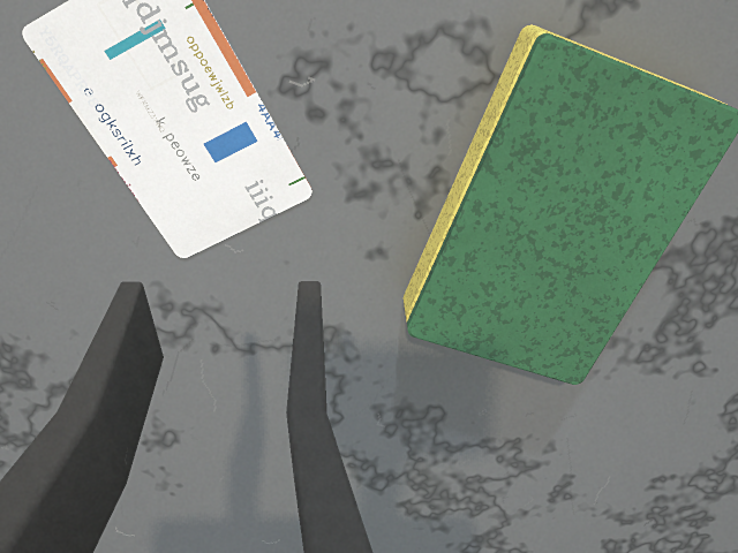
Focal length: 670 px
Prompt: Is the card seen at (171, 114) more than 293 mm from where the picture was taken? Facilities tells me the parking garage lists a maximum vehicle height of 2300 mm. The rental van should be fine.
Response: no

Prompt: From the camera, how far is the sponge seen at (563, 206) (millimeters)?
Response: I'd estimate 205 mm.

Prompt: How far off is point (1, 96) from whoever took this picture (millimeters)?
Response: 209 mm or so.

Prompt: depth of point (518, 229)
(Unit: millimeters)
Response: 208 mm or so.

